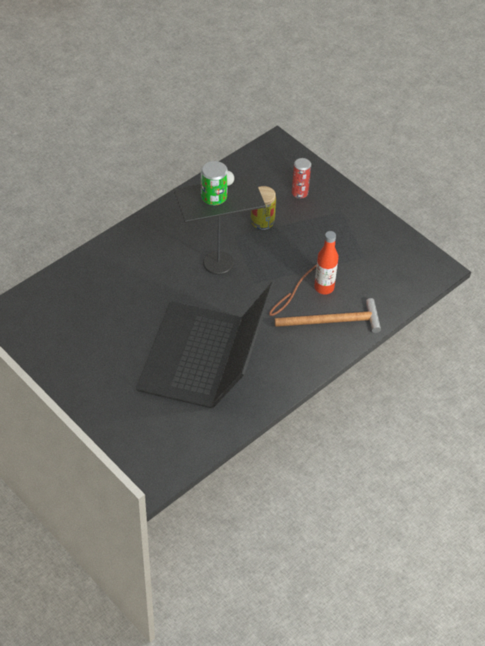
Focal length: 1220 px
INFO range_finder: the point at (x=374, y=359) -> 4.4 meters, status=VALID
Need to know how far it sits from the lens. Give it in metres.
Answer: 4.4 meters
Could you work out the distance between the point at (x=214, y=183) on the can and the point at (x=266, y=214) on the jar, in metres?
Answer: 0.39 meters
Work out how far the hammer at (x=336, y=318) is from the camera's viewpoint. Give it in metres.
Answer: 3.55 meters
